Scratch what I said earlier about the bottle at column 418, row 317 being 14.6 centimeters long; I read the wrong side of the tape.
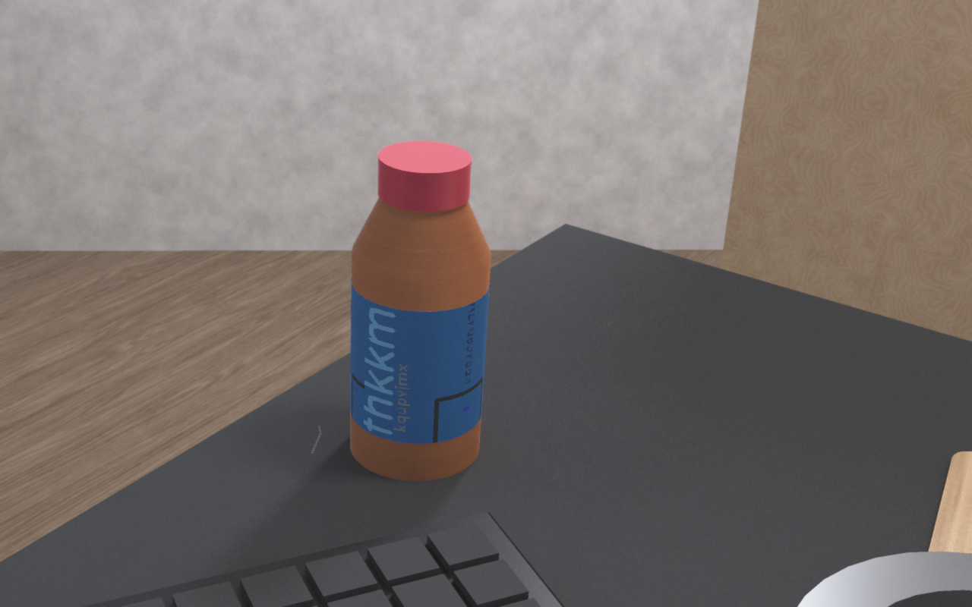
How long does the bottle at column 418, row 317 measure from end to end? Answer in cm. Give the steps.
Depth ~ 44.6 cm
Endpoints: (416, 480), (424, 141)
Apparent size = sqrt((424 - 416)**2 + (480 - 141)**2) = 339 px
Focal length ~ 1340 px
Physical size = depth * apparent size / focal length = 44.6 * 339 / 1340 = 11.3 cm
